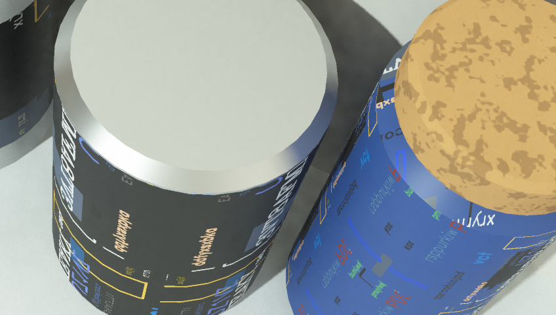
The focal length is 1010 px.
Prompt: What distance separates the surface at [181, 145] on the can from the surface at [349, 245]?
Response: 6 cm.

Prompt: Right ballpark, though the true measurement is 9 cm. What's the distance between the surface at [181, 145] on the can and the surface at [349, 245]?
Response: 9 cm.

